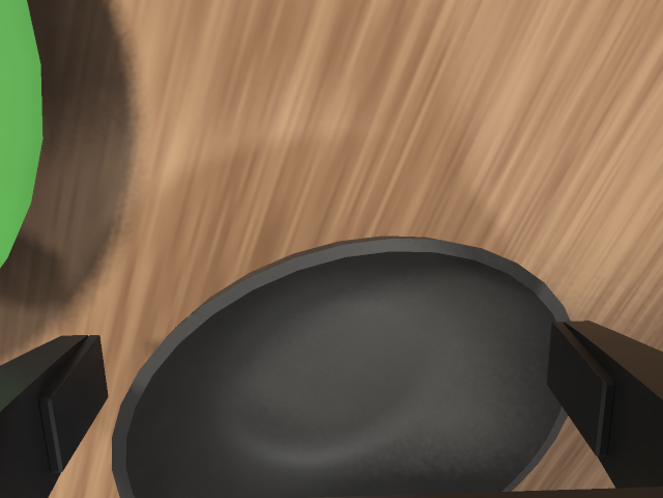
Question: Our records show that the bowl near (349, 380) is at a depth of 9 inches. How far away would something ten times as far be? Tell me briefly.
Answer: It works out to 90 inches.

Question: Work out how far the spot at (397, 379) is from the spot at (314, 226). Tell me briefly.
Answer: A string stretched from the spot at (397, 379) to the spot at (314, 226) would measure 3 inches.

